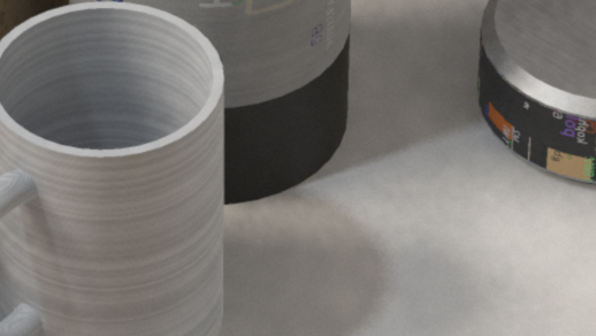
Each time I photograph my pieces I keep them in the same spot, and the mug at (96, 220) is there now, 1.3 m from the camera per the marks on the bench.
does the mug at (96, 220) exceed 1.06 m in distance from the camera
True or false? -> true
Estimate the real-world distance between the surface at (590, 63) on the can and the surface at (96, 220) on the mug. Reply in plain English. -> The segment joining the surface at (590, 63) on the can and the surface at (96, 220) on the mug has a length of 0.2 m.
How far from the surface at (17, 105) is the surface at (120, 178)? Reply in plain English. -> Between the surface at (120, 178) and the surface at (17, 105), the distance is 0.06 m.
